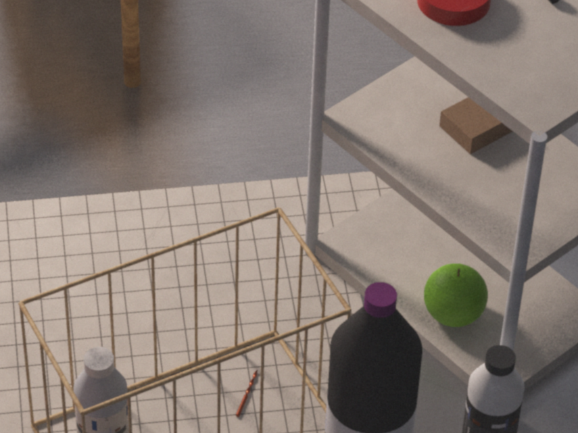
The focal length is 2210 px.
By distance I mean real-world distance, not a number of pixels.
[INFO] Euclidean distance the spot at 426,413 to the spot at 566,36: 1.5 feet.
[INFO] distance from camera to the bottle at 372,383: 6.8 feet.
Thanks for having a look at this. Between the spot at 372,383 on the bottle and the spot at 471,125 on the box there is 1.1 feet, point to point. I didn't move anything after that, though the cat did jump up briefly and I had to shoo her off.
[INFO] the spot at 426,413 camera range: 7.3 feet.
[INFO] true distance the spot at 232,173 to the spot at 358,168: 0.6 feet.
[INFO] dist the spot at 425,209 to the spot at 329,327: 0.7 feet.
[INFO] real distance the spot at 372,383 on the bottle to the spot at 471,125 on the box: 1.1 feet.
